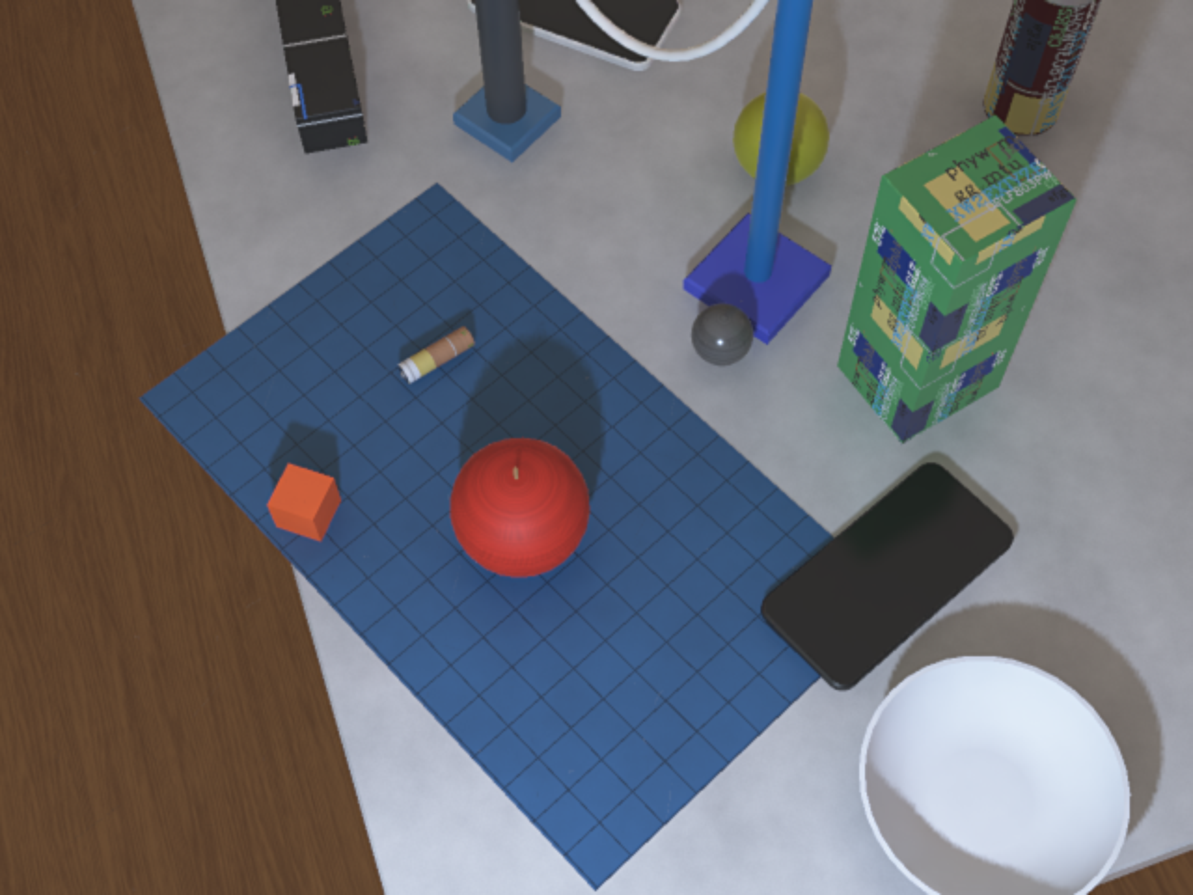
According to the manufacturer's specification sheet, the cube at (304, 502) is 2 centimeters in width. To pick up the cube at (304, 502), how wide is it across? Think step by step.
Physical size ≈ 2.0 cm (as stated)
No estimate is needed, so the answer is 2.0 cm.
